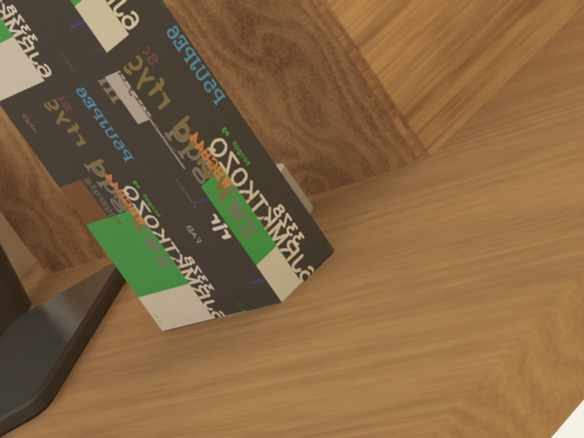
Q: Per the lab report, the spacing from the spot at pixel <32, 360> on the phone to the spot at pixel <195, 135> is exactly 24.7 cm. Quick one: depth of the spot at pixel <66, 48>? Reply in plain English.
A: 113.1 cm from the camera.
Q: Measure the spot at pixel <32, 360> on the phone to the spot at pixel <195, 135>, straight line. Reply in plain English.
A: I get 24.7 cm.
